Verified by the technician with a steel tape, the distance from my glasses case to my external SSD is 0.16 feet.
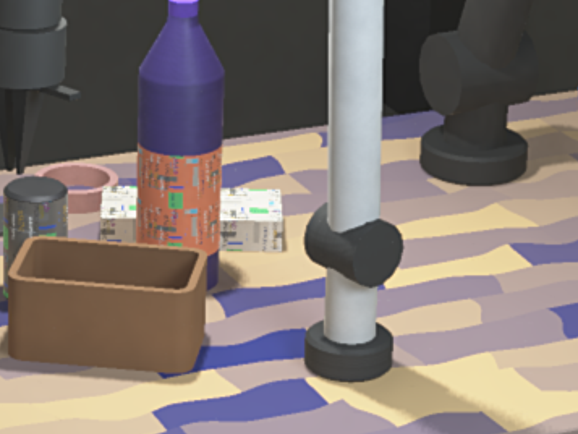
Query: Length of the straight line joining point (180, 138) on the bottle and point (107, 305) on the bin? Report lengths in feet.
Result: 0.7 feet
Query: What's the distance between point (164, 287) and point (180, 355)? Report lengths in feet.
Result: 0.4 feet
